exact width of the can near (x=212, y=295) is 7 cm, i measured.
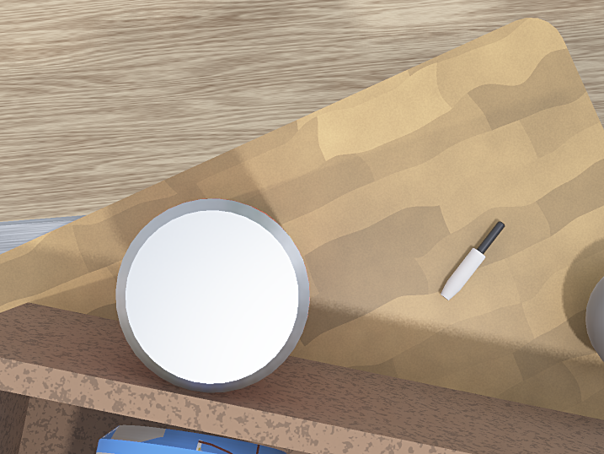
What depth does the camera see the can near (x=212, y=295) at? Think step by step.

Physical span = 7.0 cm (as stated)
Edges: (144, 227), (281, 363)
Span in pixels = sqrt((281 - 144)^2 + (363 - 227)^2) = 193 px
Focal length: about 810 px
Distance from the camera = focal length * physical span / span in pixels = 810 * 7.0 / 193 = 29.4 cm
